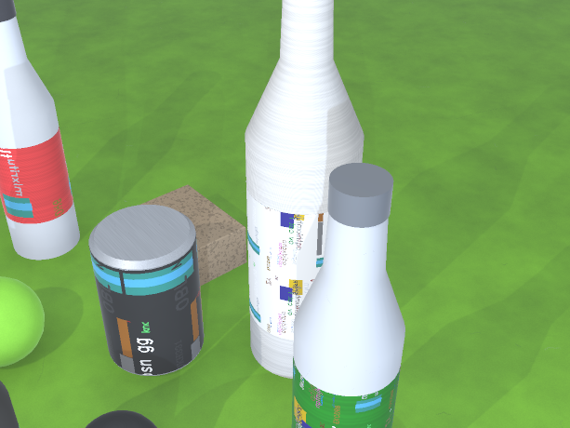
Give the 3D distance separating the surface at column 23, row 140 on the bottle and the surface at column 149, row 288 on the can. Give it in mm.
188
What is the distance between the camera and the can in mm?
496
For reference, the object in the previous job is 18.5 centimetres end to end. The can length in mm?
126
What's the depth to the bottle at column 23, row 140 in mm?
592
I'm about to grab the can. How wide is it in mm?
71
